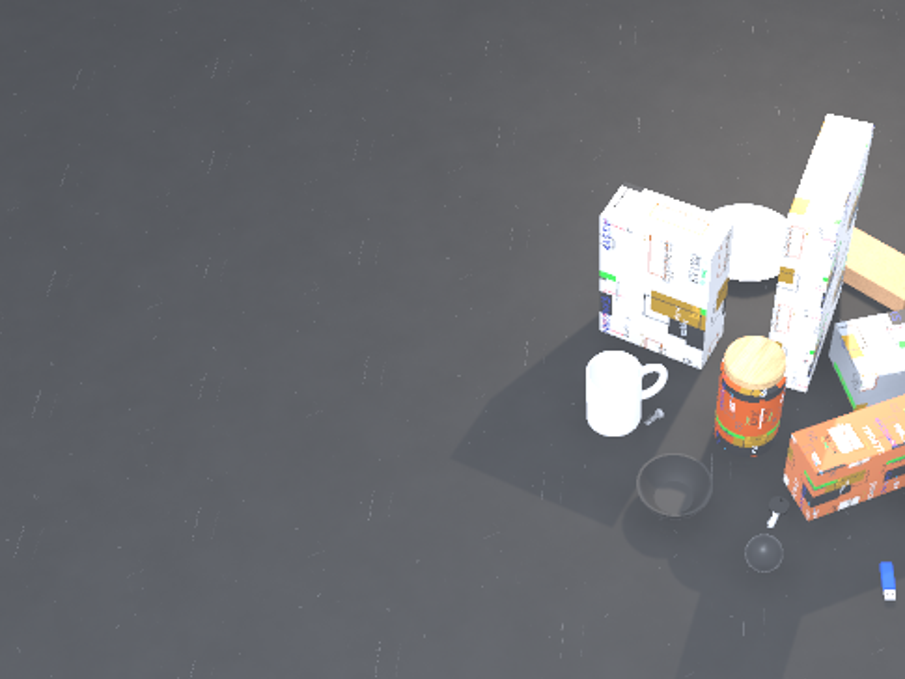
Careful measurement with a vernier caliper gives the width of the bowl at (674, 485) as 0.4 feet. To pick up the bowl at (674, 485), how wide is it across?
0.4 feet
